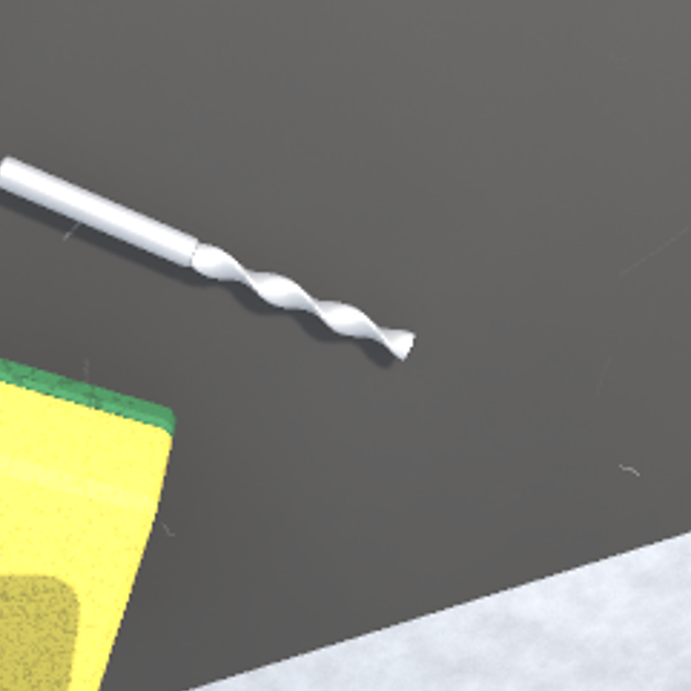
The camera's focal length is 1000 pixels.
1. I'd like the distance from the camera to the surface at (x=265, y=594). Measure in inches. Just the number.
8
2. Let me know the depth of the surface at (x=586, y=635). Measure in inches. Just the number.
57
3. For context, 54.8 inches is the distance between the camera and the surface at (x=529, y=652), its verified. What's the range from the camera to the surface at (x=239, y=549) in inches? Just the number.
7.3
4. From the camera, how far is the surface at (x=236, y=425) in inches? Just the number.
6.8
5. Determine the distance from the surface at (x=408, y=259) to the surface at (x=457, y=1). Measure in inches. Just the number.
1.5
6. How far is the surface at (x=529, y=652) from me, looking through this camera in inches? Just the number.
54.8
